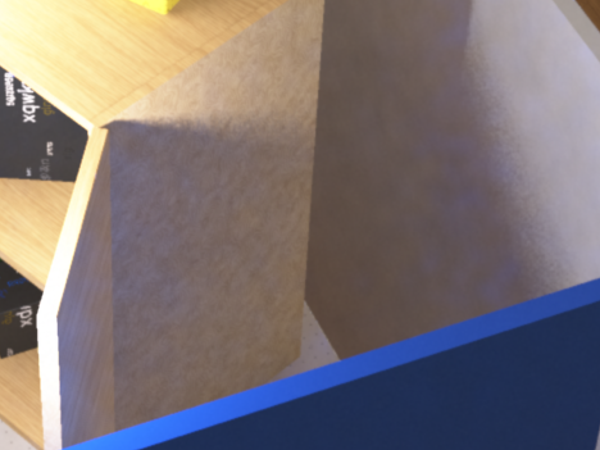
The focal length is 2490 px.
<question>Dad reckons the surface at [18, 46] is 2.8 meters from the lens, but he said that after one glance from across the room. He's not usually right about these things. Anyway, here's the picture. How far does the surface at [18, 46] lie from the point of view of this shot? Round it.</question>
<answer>2.1 meters</answer>
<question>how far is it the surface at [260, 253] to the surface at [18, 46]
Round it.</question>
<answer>0.4 meters</answer>
